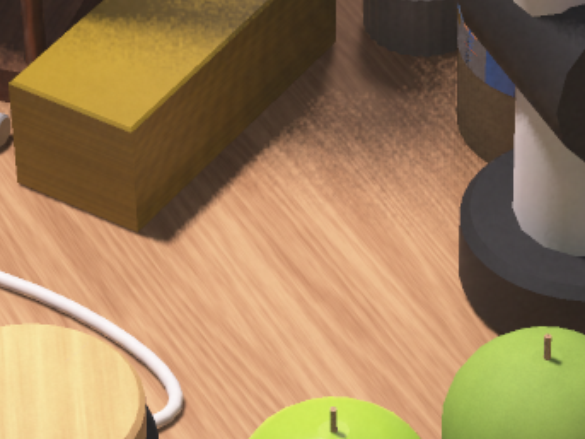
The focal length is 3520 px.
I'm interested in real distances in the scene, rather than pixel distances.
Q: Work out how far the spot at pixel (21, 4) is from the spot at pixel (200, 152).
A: about 9 cm
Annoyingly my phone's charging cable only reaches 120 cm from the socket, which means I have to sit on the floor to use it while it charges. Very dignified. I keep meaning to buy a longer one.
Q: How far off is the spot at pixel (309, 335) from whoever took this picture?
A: about 135 cm
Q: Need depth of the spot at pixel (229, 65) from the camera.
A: about 141 cm
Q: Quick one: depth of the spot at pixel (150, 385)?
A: about 133 cm
